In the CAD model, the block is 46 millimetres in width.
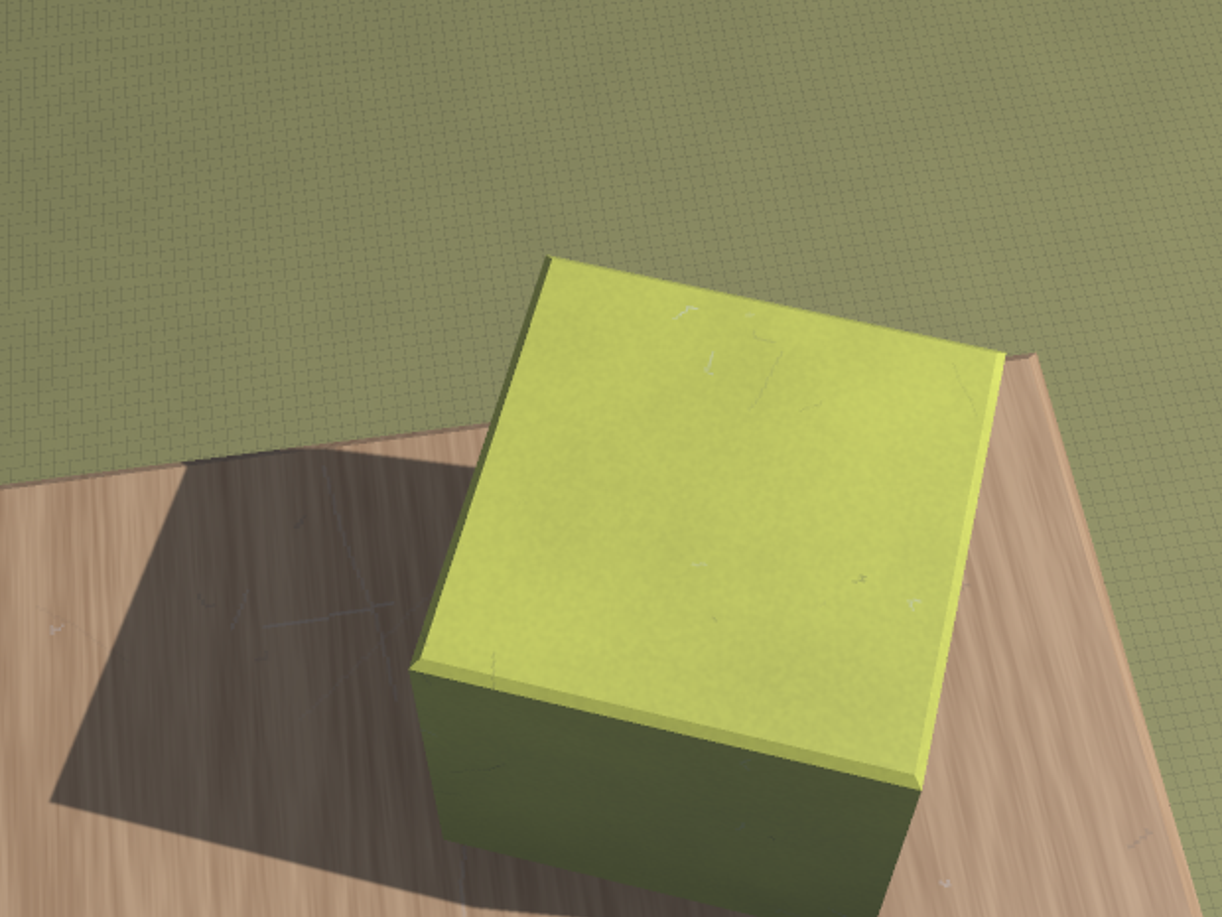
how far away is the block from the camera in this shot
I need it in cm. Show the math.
Real size = 4.6 cm, as given
Edges: (454, 531), (946, 650)
Size in the image = sqrt((946 - 454)**2 + (650 - 531)**2) = 506 px
Focal length ~ 2120 px
Distance from the camera = focal length * real size / size in the image = 2120 * 4.6 / 506 = 19.3 cm
